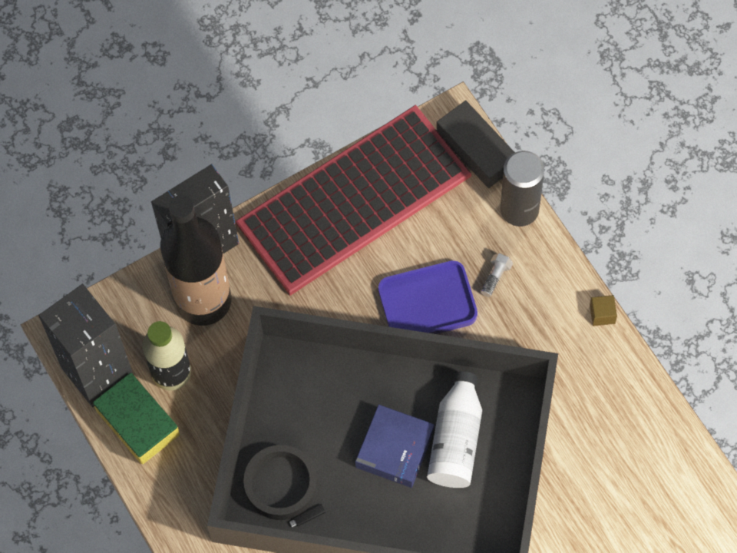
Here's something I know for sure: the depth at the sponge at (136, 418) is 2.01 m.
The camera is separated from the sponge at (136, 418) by 2.01 m.
